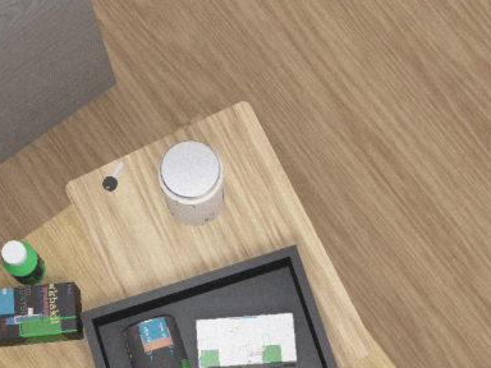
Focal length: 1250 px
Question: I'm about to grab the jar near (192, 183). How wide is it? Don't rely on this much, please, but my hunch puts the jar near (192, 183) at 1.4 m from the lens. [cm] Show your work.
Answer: Depth ≈ 161.5 cm
Edge pixels: (160, 183), (224, 183)
Apparent size = 224 − 160 = 64 px
Physical size = depth × apparent size ÷ focal length = 161.5 × 64 ÷ 1250 = 8.3 cm
